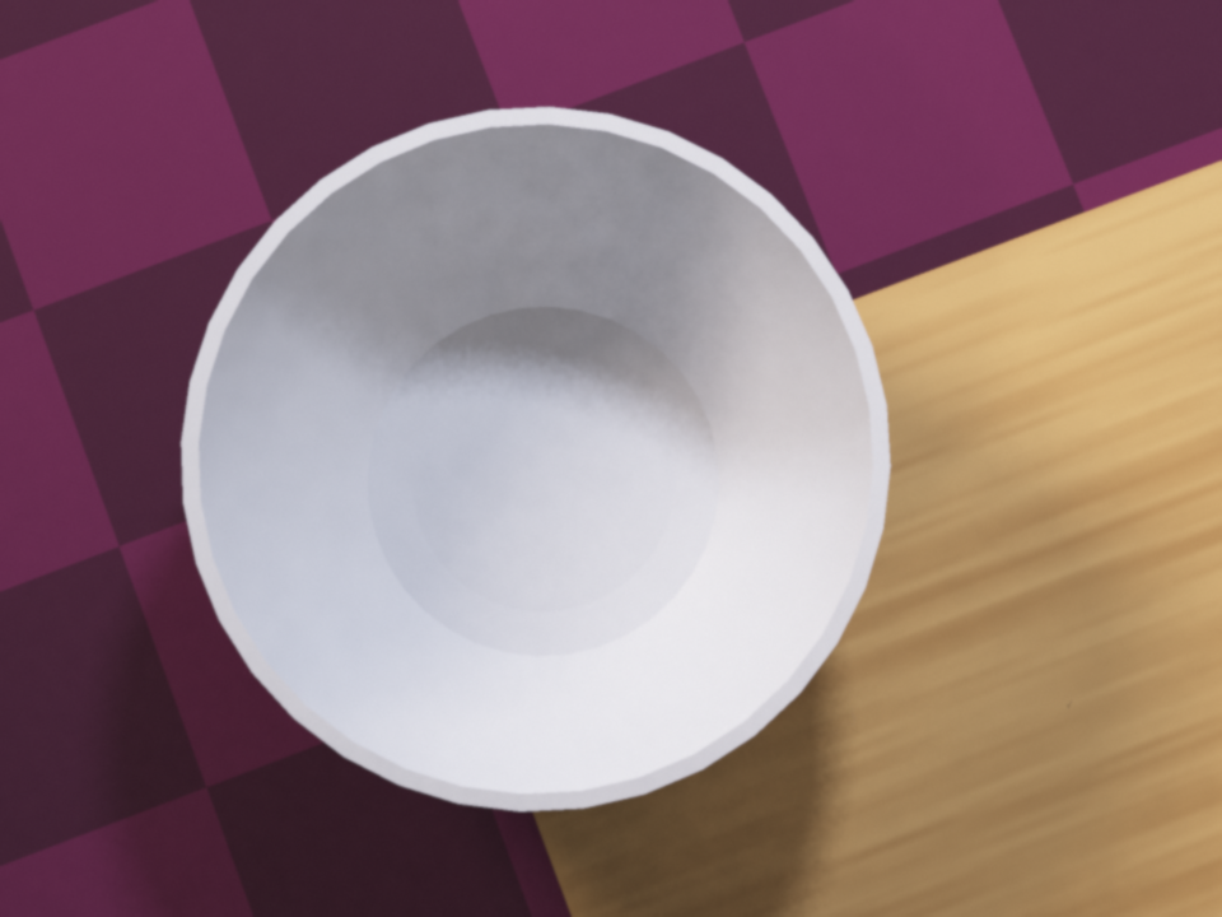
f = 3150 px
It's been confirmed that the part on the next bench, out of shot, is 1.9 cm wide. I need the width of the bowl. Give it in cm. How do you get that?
Distance: about 54.9 cm
Edge pixels: (221, 302), (850, 616)
Apparent size = sqrt((850 - 221)^2 + (616 - 302)^2) = 703 px
Real size = distance * apparent size / focal length = 54.9 * 703 / 3150 = 12.3 cm
